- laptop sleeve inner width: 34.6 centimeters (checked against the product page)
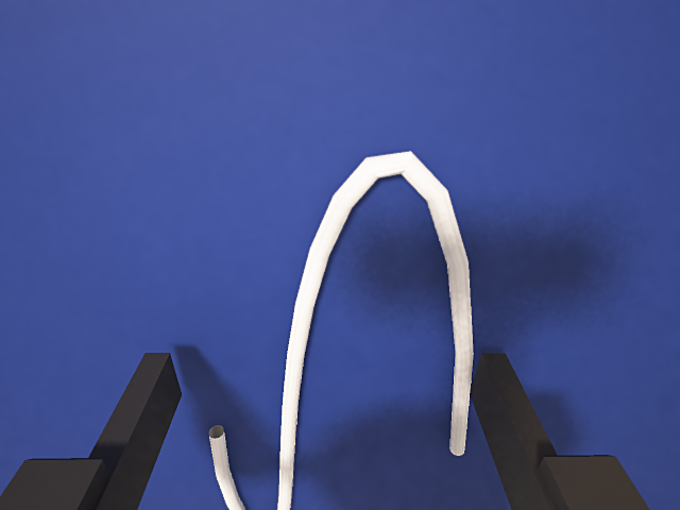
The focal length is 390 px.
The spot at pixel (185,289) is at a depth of 13.2 centimeters.
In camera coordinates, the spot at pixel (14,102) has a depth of 10.1 centimeters.
